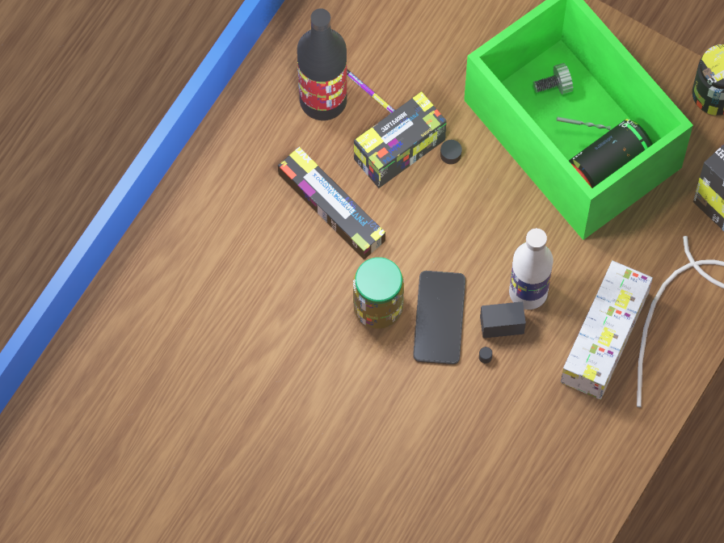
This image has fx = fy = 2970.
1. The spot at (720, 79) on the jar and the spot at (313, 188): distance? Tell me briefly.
Roughly 0.65 m in a straight line.
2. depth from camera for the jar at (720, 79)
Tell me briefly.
Its depth is about 4.61 m.
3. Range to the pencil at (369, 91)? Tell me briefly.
4.72 m.
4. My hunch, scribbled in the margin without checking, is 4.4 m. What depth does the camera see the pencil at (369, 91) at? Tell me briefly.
That's 4.72 m.
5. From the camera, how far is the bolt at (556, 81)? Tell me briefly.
Roughly 4.69 m.
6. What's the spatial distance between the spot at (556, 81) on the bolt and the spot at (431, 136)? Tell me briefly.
Estimated: 0.23 m.
